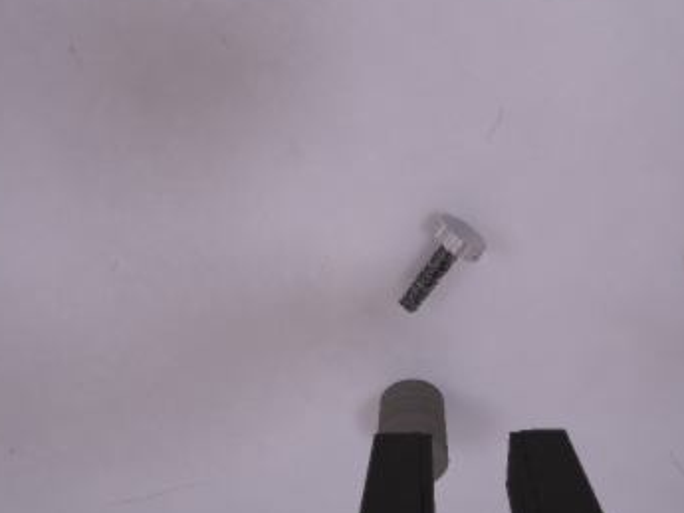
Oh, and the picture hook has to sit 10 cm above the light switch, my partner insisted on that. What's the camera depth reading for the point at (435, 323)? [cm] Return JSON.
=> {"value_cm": 21}
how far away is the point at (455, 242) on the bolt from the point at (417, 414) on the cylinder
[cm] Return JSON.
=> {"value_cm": 7.3}
